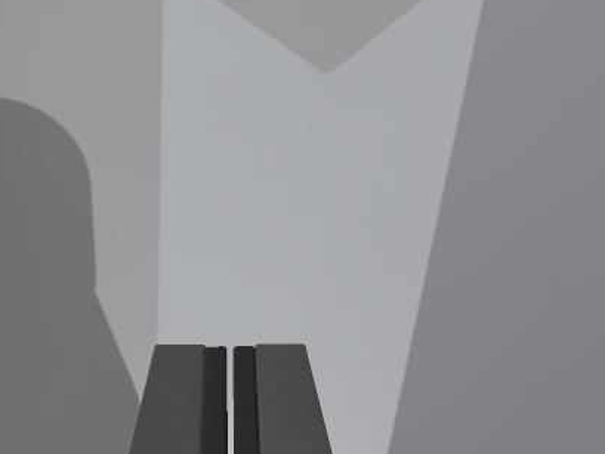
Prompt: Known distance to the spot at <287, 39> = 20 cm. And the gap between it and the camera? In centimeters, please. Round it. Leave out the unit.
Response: 20

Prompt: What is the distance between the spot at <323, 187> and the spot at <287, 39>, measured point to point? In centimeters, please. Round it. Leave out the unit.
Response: 4

